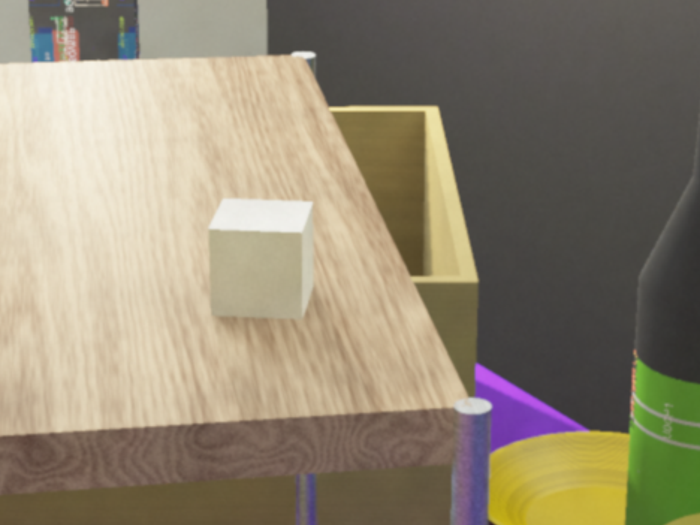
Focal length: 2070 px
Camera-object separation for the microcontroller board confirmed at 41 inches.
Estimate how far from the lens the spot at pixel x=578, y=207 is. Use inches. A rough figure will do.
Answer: Maybe 66 inches.
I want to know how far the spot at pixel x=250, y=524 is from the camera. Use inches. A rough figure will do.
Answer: Its depth is about 41 inches.
